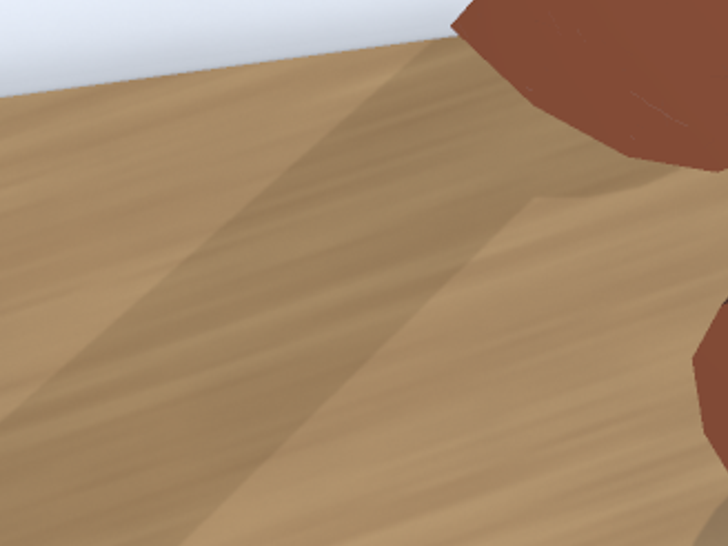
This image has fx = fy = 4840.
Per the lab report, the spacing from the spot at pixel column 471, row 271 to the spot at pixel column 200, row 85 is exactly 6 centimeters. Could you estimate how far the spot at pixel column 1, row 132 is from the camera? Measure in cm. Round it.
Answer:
81 centimeters
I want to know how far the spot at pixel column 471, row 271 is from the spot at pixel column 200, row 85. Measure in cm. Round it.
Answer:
6 centimeters
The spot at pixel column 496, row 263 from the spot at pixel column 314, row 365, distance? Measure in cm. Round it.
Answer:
4 centimeters
